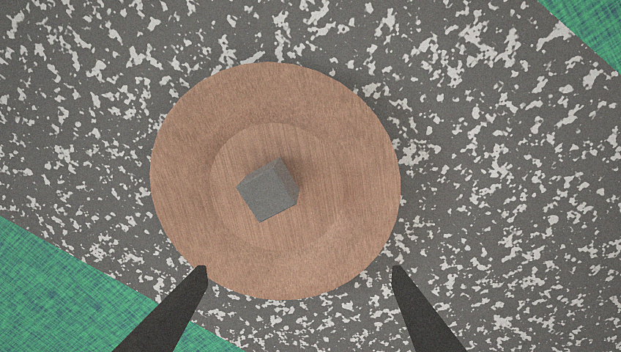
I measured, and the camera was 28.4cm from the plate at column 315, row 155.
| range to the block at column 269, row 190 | 25.3cm |
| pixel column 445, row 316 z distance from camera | 34.2cm |
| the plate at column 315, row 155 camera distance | 28.4cm |
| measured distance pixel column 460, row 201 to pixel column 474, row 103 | 10.1cm |
